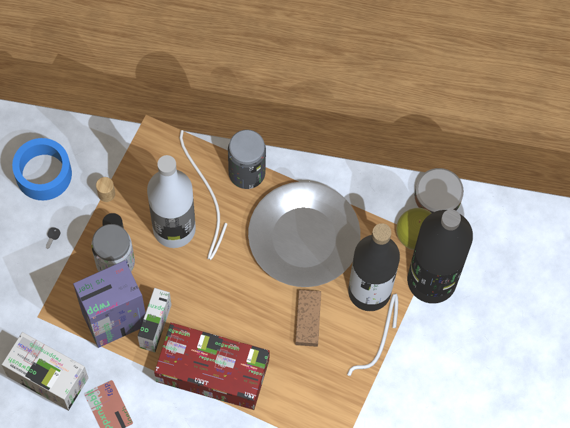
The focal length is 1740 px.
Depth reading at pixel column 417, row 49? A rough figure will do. 3.9 meters
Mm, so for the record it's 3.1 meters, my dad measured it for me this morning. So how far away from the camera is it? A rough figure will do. 3.1 meters
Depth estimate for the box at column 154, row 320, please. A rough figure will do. 2.4 meters
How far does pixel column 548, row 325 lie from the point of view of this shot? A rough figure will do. 2.4 meters
